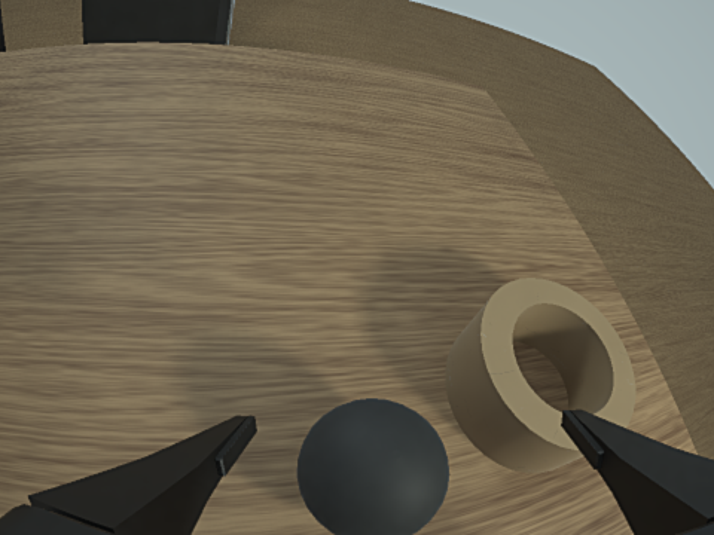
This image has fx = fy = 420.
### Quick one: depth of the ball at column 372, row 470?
about 0.14m

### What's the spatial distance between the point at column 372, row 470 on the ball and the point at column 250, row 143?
about 0.29m

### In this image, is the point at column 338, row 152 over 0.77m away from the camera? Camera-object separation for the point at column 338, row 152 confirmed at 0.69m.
nope

